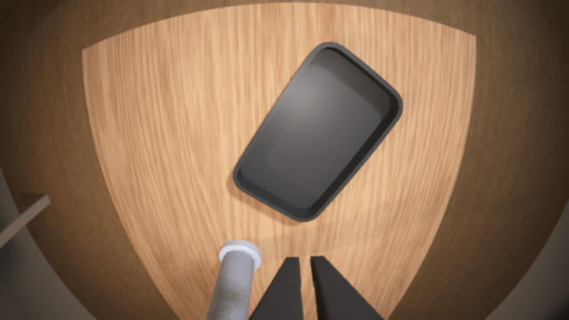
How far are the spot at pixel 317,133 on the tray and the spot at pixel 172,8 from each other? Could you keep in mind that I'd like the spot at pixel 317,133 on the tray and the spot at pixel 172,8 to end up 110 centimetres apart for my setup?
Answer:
I'd say 108.2 centimetres.
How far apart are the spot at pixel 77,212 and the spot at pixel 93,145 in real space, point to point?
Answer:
About 92 centimetres, straight-line.
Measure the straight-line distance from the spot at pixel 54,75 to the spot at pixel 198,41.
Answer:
Looks like 178.4 centimetres.
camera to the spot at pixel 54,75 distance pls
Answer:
Maybe 91.7 centimetres.
